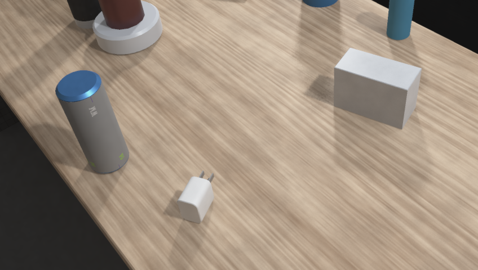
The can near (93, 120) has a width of 5.1 centimetres.
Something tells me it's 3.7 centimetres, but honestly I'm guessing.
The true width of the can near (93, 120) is 5.1 centimetres.
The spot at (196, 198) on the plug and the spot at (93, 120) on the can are 15.1 centimetres apart.
